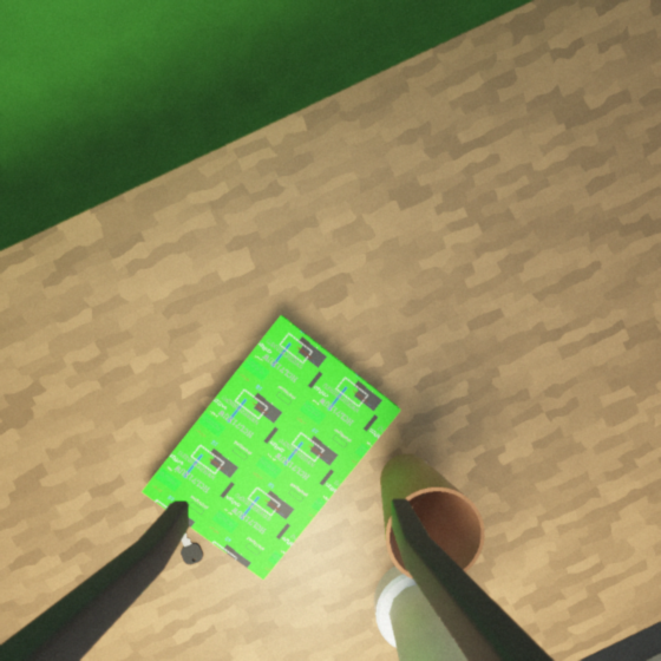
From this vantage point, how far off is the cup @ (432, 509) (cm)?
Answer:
About 40.3 cm
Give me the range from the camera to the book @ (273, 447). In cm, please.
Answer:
About 40.2 cm
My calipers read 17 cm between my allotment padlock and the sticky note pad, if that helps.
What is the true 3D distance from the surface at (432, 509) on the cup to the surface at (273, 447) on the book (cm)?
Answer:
About 16.9 cm
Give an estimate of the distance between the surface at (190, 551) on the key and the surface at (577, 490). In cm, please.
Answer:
About 41.2 cm
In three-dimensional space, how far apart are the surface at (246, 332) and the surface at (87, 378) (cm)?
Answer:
About 16.4 cm
